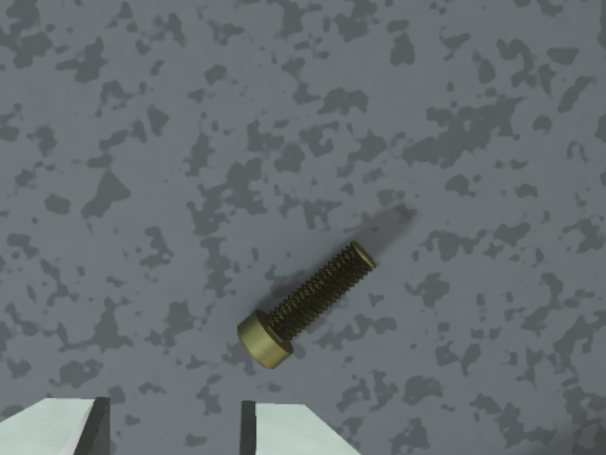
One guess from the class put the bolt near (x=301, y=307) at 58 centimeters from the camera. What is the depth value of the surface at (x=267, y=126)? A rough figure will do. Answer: 30 centimeters
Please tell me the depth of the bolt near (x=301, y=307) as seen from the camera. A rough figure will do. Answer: 31 centimeters
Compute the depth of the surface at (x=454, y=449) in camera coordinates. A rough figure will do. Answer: 36 centimeters
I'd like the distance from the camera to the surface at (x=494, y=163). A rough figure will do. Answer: 32 centimeters
